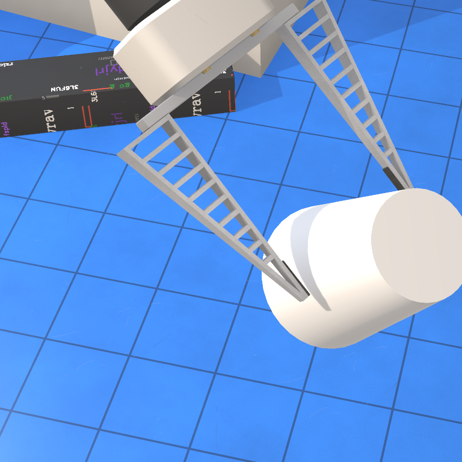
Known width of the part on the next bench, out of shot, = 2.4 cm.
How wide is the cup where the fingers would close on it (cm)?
~6.9 cm.

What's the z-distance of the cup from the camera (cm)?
~58.4 cm.

